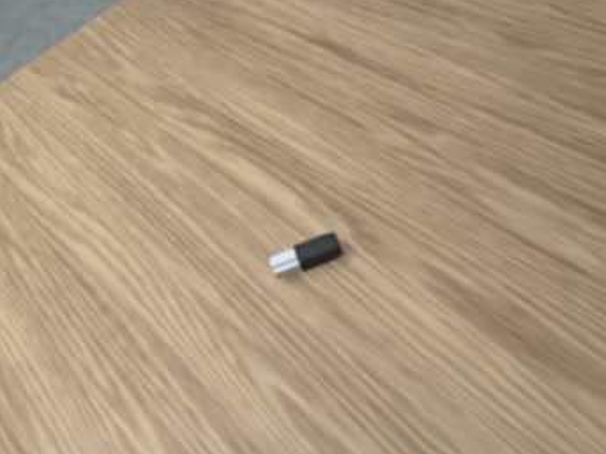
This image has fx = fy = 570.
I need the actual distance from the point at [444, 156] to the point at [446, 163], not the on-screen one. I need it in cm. 0.6 centimetres or so.
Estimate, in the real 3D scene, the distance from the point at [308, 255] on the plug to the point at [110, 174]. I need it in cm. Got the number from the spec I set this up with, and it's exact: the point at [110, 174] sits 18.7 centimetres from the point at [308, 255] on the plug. I get 18.7 centimetres.
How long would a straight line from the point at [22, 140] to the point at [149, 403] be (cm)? Straight line: 28.6 centimetres.
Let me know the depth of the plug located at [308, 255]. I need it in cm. The camera is 32.2 centimetres from the plug located at [308, 255].
